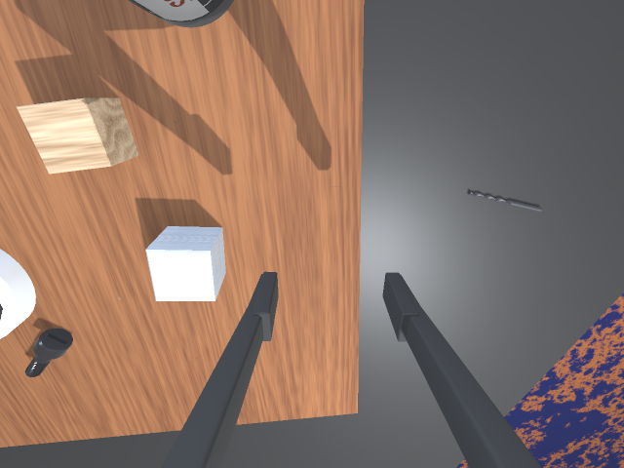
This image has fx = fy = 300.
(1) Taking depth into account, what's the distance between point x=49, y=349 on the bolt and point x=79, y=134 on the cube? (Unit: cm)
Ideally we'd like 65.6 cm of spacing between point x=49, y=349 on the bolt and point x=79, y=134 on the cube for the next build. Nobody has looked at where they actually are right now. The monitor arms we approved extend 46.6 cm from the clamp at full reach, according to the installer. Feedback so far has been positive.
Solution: 18.4
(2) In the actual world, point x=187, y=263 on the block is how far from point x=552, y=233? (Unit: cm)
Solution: 28.5
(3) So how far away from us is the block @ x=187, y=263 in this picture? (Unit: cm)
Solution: 19.3
